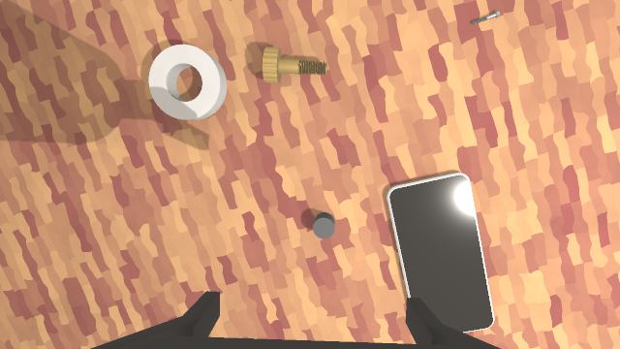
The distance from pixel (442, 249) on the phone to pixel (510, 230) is 6.5cm.
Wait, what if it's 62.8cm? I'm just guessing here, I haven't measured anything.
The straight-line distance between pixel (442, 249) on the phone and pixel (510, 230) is 6.5cm.
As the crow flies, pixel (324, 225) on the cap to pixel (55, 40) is 29.8cm.
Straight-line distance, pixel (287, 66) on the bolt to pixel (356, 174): 11.3cm.
